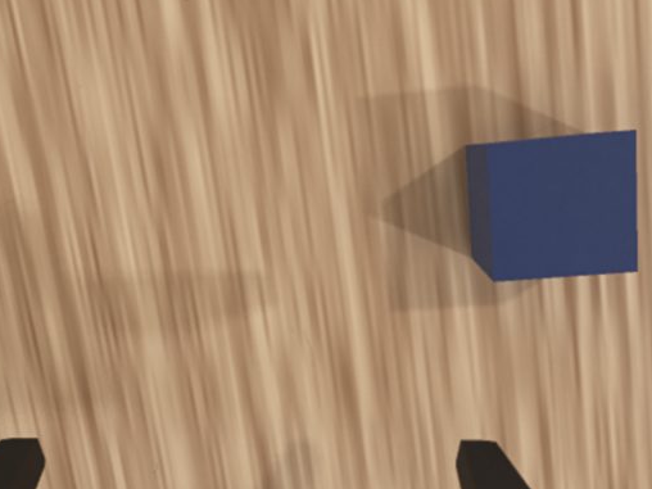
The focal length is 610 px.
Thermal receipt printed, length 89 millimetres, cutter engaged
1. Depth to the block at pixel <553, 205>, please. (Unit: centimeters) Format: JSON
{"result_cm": 14.1}
